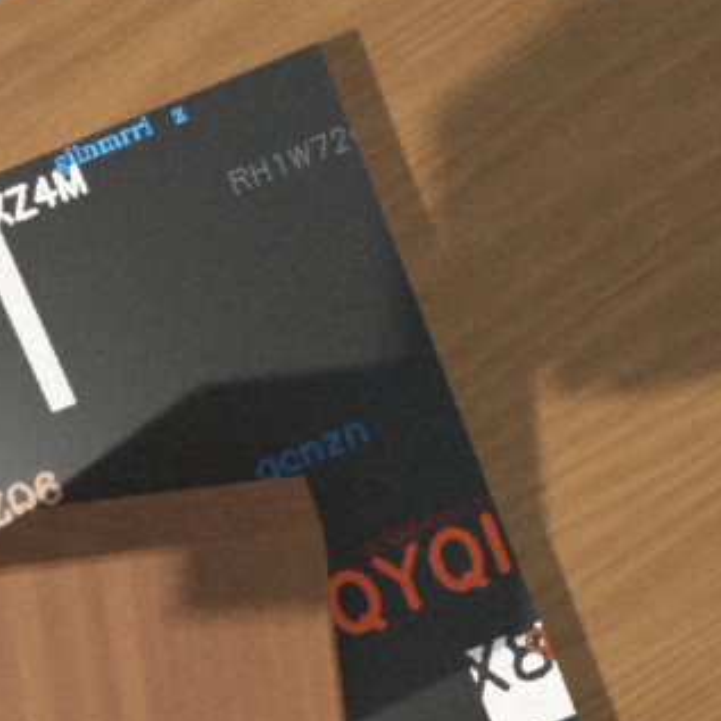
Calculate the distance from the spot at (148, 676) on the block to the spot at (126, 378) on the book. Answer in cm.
That's roughly 7.5 cm.

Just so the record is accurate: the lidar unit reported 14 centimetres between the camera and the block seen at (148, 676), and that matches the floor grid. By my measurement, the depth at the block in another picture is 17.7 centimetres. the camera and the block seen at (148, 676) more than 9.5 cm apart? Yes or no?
Yes

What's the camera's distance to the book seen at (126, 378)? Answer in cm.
20 cm.

